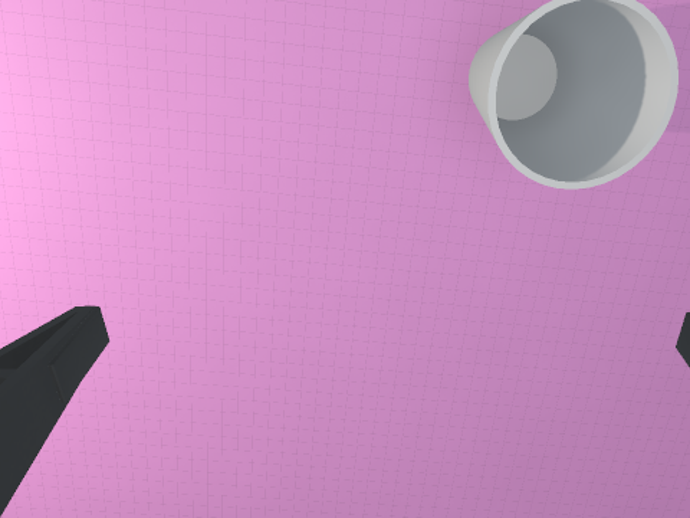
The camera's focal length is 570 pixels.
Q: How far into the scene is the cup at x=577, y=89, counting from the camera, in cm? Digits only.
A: 29
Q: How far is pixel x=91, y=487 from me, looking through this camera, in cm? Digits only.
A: 43
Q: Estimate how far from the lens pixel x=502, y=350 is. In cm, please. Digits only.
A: 38.1
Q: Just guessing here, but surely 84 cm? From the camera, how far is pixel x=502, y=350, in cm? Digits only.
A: 38.1
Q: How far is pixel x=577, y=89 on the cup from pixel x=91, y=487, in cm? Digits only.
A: 41.8
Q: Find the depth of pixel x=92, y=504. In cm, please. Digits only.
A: 43.6
